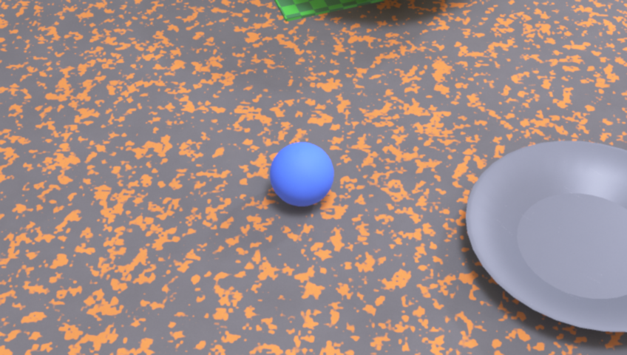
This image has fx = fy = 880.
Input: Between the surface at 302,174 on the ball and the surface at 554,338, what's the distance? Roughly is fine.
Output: 0.17 meters
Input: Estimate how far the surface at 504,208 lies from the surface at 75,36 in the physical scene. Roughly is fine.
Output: 0.36 meters
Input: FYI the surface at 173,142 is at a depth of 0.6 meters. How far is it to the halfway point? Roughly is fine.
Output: 0.3 meters
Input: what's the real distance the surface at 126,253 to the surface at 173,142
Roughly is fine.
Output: 0.1 meters
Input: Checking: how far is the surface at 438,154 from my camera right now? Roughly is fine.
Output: 0.59 meters
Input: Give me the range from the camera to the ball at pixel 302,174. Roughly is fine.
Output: 0.53 meters
